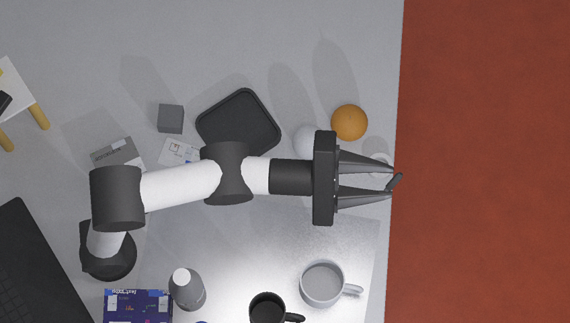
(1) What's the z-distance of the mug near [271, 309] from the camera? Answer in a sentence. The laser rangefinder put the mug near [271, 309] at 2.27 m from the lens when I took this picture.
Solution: The camera is 2.27 m from the mug near [271, 309].
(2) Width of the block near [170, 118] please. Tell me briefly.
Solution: 0.05 m
